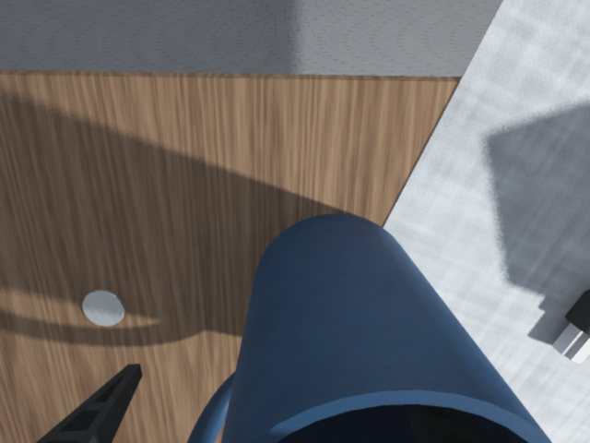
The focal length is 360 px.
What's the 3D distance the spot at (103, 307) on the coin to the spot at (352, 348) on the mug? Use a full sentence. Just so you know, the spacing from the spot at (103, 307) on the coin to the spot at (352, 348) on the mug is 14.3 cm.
Measured point to point, the spot at (103, 307) on the coin and the spot at (352, 348) on the mug are 14.3 cm apart.
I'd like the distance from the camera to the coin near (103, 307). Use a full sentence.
The coin near (103, 307) has a depth from the camera of 17 cm.
